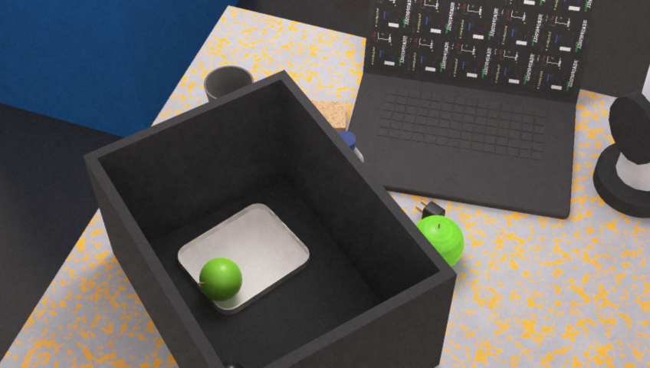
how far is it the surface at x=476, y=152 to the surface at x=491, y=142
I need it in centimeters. 3.4 centimeters
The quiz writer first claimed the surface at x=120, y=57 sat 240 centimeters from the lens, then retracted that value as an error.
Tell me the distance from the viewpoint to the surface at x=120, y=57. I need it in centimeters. 218.6 centimeters
